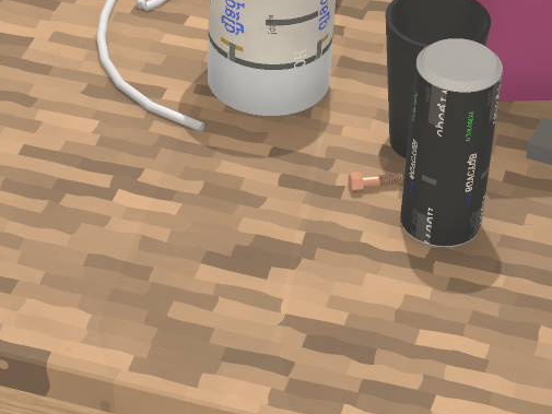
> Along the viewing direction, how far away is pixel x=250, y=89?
The depth is 133.1 centimeters.
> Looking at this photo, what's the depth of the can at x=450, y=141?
Roughly 118.3 centimeters.
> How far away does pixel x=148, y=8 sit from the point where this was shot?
About 143.3 centimeters from the camera.
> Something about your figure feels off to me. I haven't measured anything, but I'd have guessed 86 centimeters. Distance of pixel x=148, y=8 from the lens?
Approximately 143.3 centimeters.
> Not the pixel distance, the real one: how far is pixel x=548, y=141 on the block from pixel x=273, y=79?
19.3 centimeters
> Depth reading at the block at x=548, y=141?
Maybe 131.3 centimeters.
